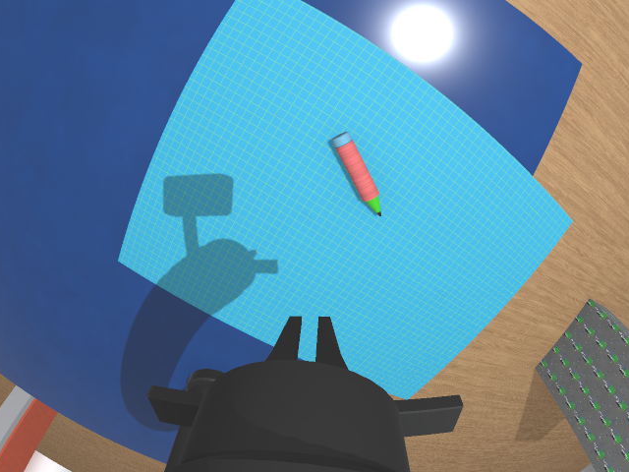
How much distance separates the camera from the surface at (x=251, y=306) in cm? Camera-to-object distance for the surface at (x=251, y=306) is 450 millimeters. The depth is 45 centimetres.
